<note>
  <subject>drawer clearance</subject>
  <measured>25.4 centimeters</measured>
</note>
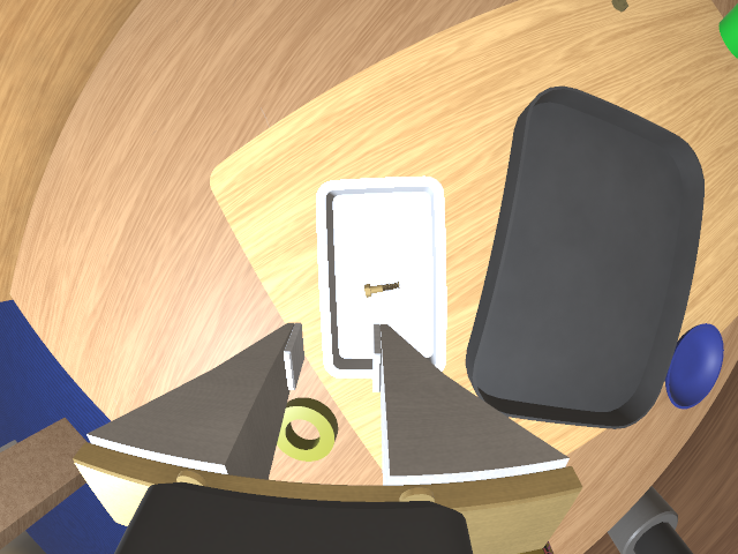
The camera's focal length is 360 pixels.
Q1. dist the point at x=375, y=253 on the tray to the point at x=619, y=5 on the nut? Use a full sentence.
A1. The Euclidean distance from the point at x=375, y=253 on the tray to the point at x=619, y=5 on the nut measures 36.9 centimeters.

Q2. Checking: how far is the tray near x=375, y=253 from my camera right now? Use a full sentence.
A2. The tray near x=375, y=253 has a depth from the camera of 28.8 centimeters.

